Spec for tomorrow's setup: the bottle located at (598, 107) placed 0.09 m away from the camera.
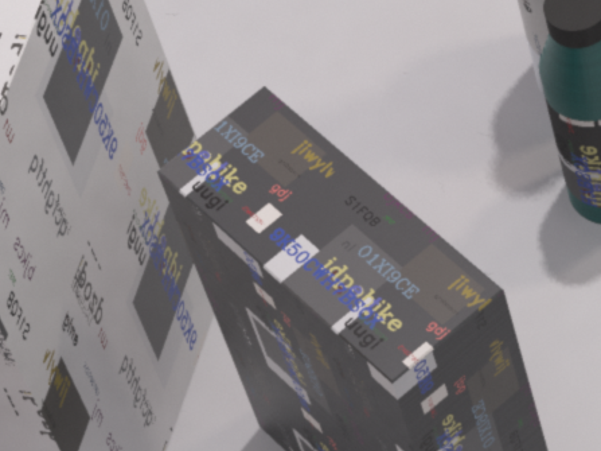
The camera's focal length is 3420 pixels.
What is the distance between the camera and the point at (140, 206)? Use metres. ~1.55 m
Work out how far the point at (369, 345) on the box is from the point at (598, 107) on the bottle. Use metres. ~0.24 m
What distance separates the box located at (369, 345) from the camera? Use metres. ~1.38 m
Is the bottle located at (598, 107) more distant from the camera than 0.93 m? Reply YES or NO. YES
